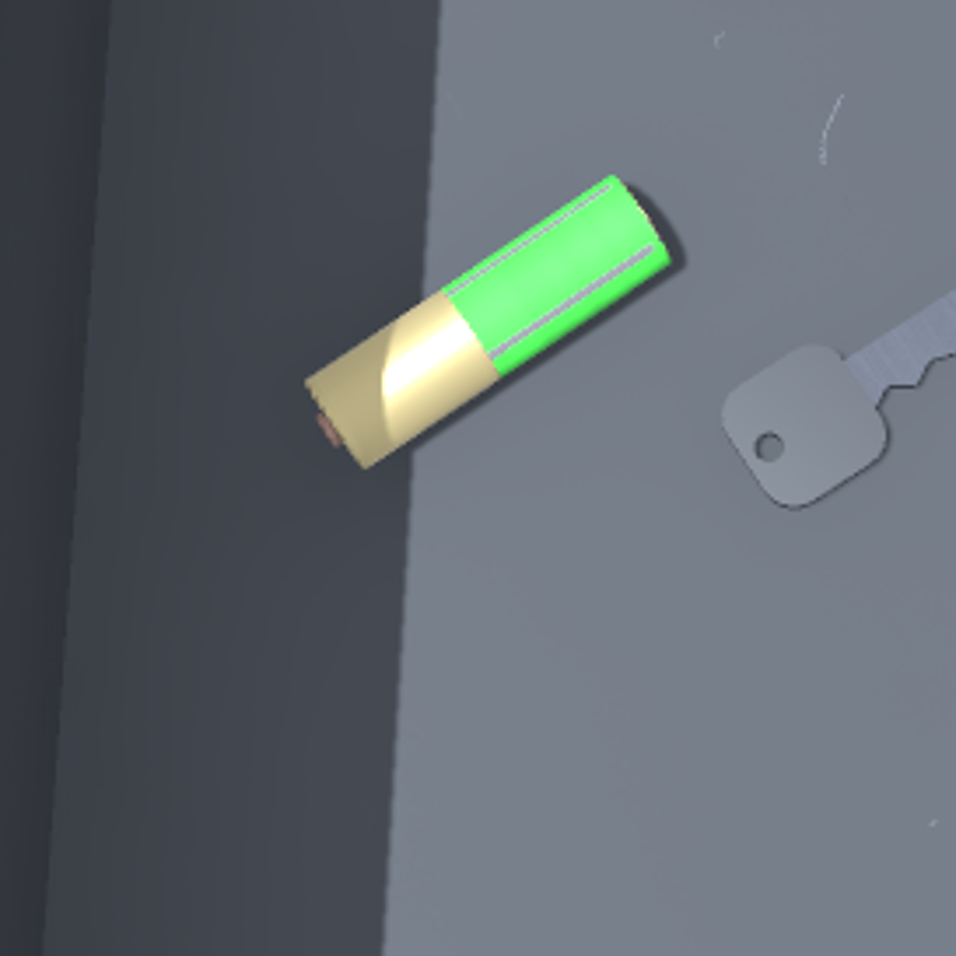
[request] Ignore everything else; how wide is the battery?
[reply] Roughly 1.3 centimetres.
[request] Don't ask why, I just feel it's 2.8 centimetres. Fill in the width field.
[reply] Around 1.3 centimetres across.
